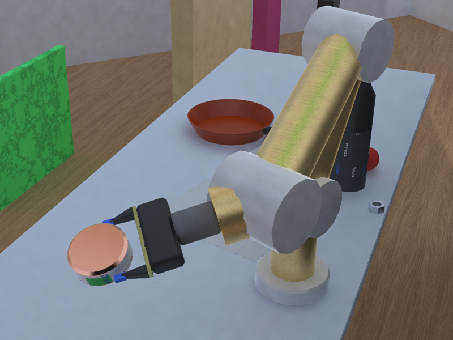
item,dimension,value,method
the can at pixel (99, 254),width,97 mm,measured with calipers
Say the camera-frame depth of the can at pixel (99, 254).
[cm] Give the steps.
Physical size = 9.7 cm (given)
Edge pixels: (72, 268), (128, 240)
Apparent size = √((128 − 72)² + (268 − 240)²) = 63 px
Focal length ≈ 730 px
Depth = focal length × physical size / apparent size = 730 × 9.7 / 63 = 112.4 cm
